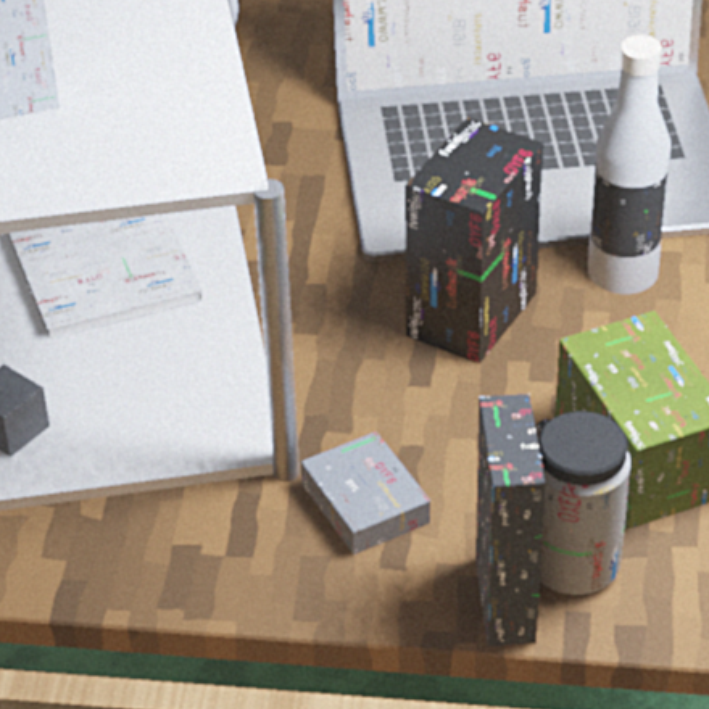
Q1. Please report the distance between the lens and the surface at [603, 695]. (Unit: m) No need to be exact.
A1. around 2.4 m

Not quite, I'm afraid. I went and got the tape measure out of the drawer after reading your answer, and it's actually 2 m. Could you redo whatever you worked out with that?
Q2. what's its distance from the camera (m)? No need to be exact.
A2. 2 m

